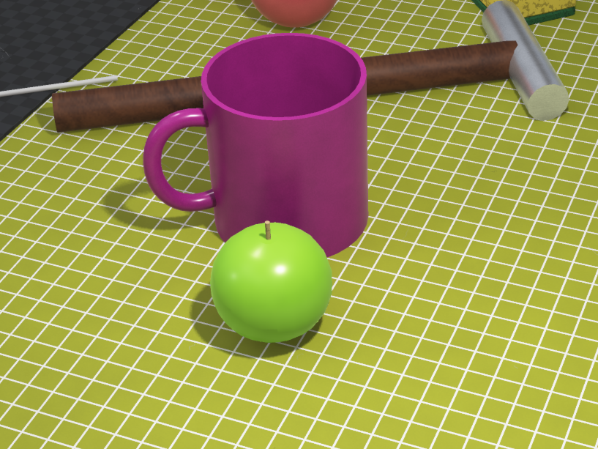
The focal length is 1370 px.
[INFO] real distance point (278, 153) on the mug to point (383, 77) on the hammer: 7 in
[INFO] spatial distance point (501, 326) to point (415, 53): 9 in
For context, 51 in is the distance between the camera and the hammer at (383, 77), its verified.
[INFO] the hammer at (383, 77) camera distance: 51 in
